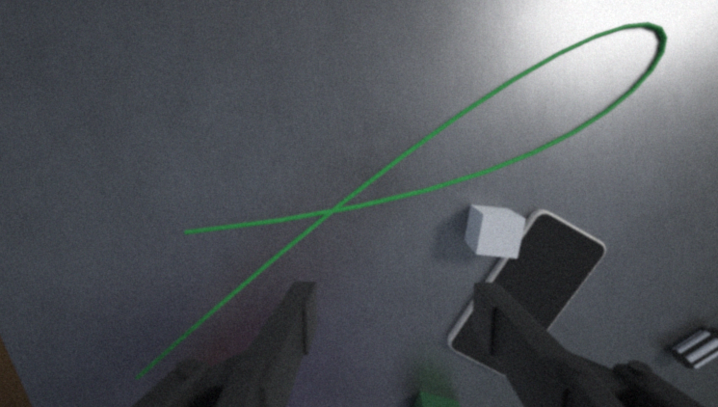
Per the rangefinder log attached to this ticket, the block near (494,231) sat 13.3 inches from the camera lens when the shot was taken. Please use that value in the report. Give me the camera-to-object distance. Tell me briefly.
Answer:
Depth: 13.3 inches.
